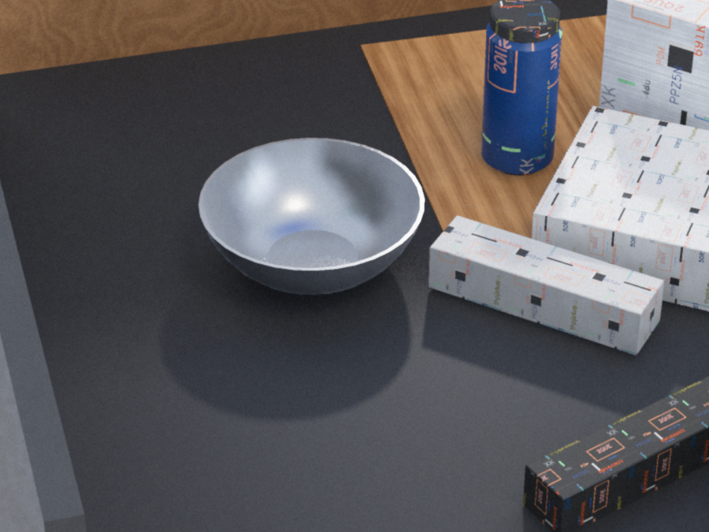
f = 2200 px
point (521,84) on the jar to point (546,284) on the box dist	0.2 meters
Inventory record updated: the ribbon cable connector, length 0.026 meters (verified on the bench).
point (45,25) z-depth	2.2 meters
